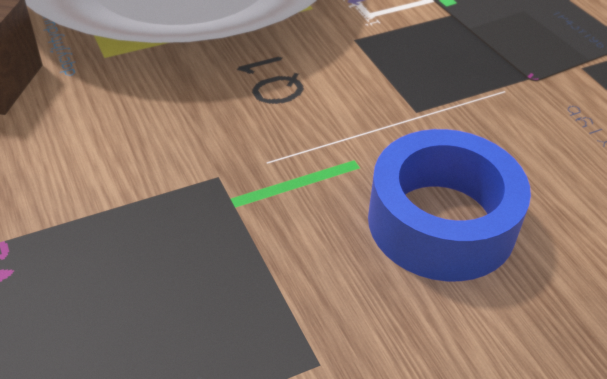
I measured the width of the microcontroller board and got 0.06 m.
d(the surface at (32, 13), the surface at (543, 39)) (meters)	0.21
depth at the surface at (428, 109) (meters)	0.28
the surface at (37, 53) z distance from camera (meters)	0.29
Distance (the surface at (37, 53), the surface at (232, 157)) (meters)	0.09
